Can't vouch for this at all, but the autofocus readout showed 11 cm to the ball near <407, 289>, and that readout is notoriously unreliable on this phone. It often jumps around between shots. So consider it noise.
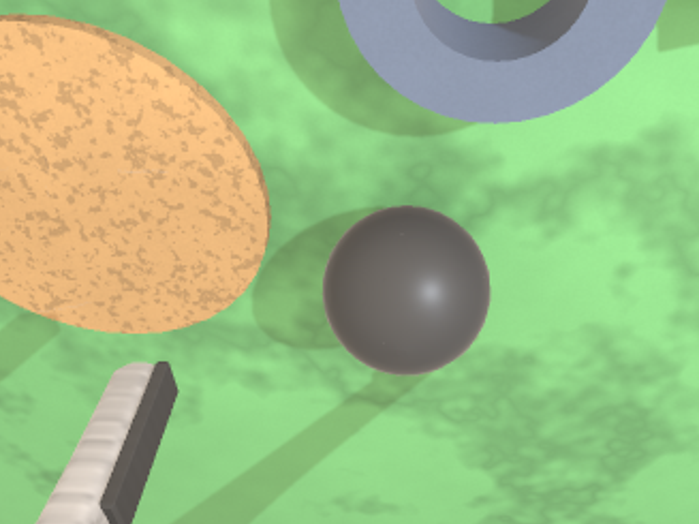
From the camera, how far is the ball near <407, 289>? ~14.3 cm
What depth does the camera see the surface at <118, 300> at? ~20 cm
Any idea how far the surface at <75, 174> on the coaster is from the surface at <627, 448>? ~18.8 cm
